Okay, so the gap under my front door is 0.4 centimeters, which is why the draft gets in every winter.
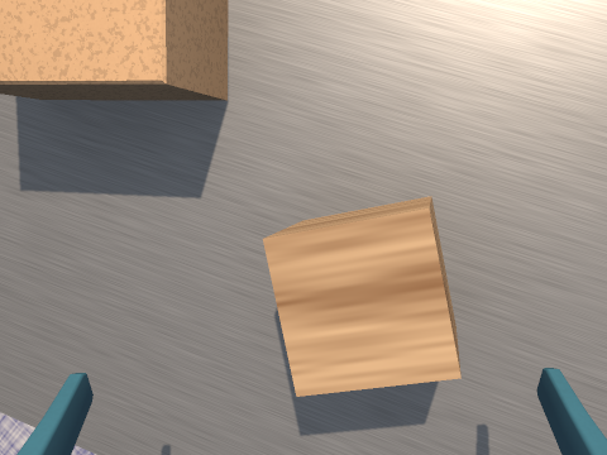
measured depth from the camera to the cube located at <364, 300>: 13.6 centimeters
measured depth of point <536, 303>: 16.7 centimeters
